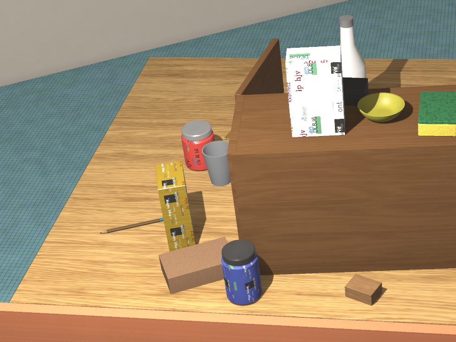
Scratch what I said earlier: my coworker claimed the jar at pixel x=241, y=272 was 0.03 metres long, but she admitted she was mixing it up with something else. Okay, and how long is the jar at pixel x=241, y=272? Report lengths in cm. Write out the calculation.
Distance from the camera ≈ 191.7 cm
Edges: (236, 239), (246, 304)
Span in pixels = sqrt((246 - 236)^2 + (304 - 239)^2) = 66 px
Focal length ≈ 1010 px
True span = distance from the camera * span in pixels / focal length = 191.7 * 66 / 1010 = 12.5 cm
